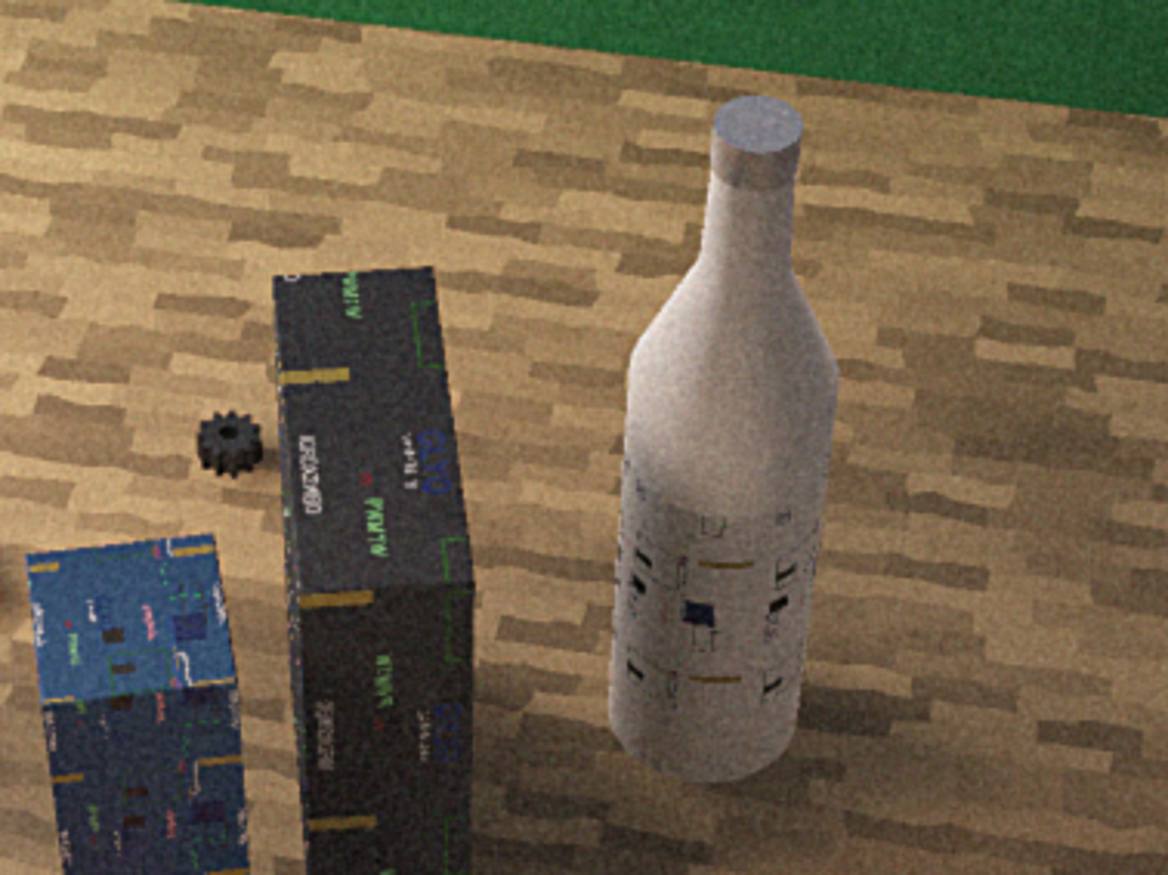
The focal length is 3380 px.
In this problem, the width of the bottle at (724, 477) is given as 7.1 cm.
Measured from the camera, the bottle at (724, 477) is 118.8 cm away.
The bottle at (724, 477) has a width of 7.1 cm.
